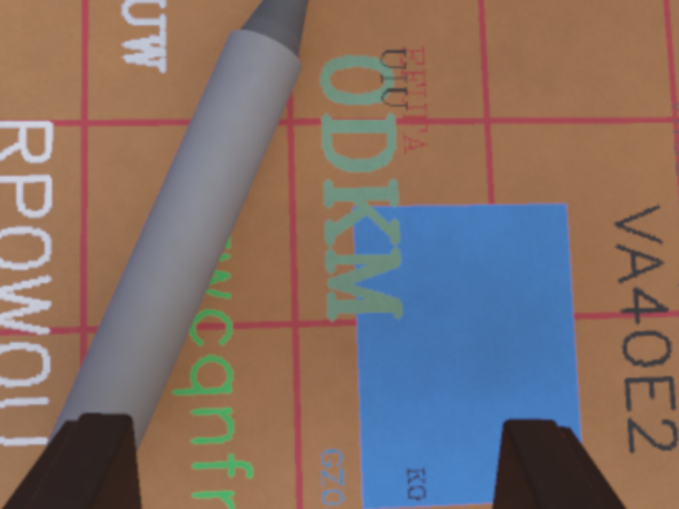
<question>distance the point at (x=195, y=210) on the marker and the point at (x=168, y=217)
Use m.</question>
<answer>That's roughly 0.005 m.</answer>
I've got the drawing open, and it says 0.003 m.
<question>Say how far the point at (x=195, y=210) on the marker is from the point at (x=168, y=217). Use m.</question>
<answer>It's 0.003 m, as stated.</answer>
